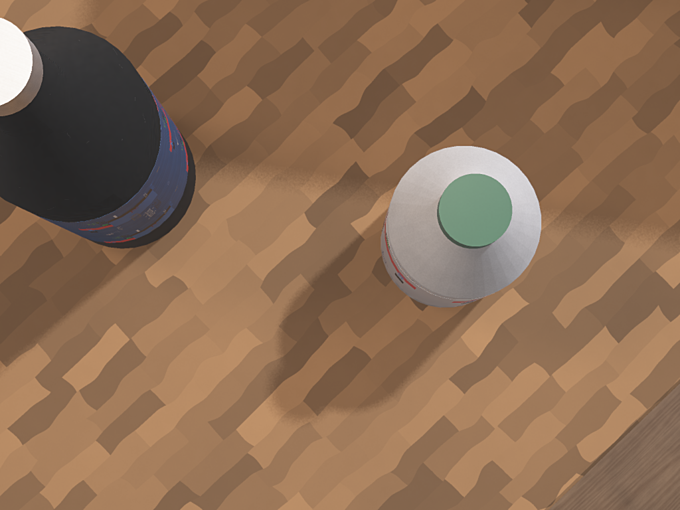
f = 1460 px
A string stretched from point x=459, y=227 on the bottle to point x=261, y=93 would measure 0.214 meters.
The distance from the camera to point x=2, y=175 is 0.565 meters.
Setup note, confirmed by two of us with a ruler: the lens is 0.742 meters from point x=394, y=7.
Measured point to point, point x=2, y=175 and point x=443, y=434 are 0.284 meters apart.
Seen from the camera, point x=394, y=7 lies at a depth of 0.742 meters.
